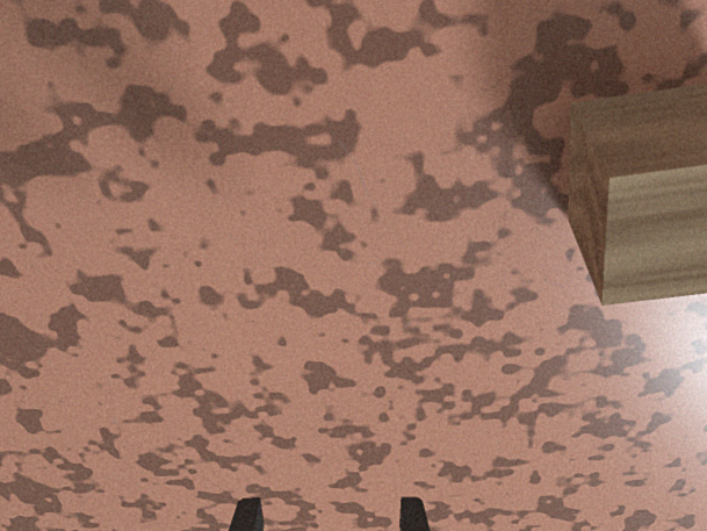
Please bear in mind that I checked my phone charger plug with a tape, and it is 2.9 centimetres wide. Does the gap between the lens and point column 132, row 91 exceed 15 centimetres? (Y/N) N
